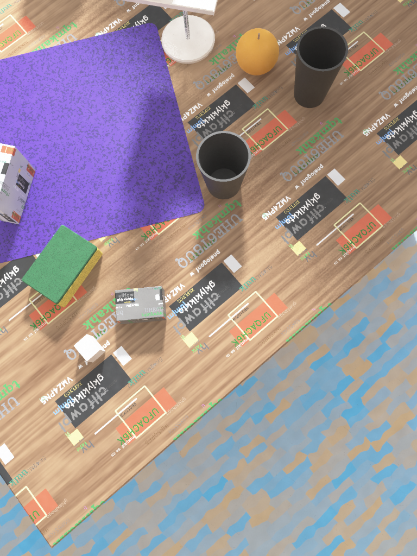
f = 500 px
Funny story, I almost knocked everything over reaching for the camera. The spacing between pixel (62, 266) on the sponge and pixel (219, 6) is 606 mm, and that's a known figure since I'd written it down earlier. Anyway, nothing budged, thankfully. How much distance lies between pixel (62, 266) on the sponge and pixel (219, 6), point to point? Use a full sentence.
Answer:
The segment joining pixel (62, 266) on the sponge and pixel (219, 6) has a length of 606 mm.
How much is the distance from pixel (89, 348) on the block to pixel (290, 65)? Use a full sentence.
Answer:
Going straight from pixel (89, 348) on the block to pixel (290, 65) covers 649 mm.
